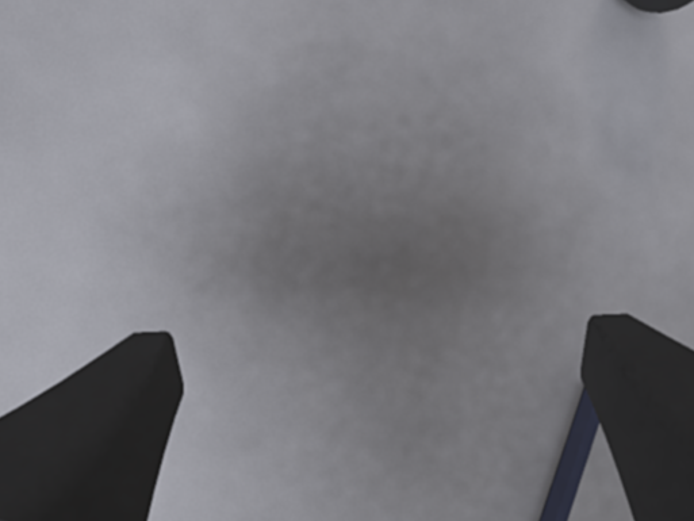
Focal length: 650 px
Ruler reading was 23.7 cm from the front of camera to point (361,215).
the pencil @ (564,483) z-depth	24.8 cm.
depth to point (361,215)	23.7 cm.
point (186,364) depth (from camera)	21.8 cm.
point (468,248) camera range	24.9 cm.
